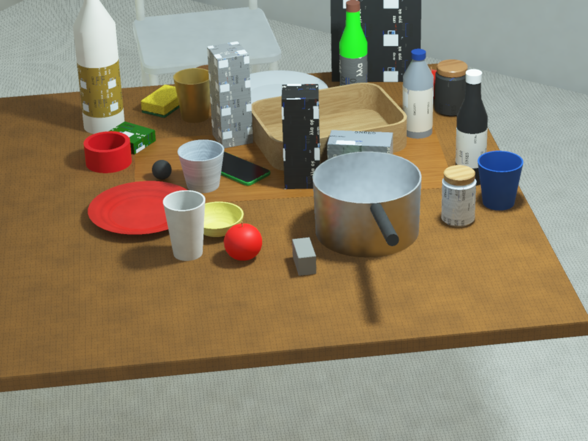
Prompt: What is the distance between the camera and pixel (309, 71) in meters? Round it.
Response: Its depth is about 5.7 m.

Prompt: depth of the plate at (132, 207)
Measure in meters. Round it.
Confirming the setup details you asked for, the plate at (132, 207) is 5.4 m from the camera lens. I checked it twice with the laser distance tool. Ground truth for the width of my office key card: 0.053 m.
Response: That's given as 5.4 m.

